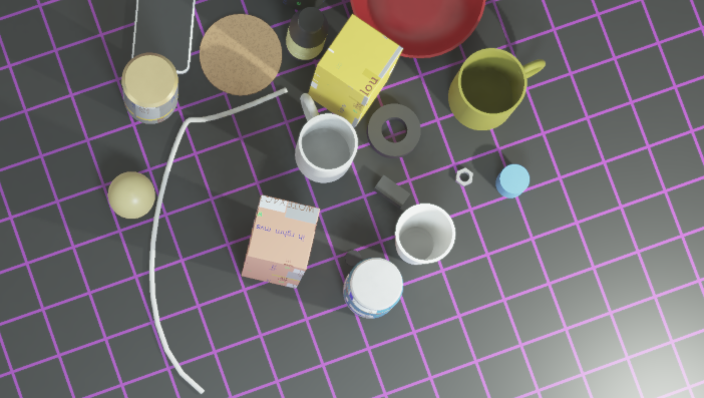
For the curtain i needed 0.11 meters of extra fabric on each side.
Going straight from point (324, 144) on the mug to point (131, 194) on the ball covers 0.25 meters.
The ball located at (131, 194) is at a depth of 2.84 meters.
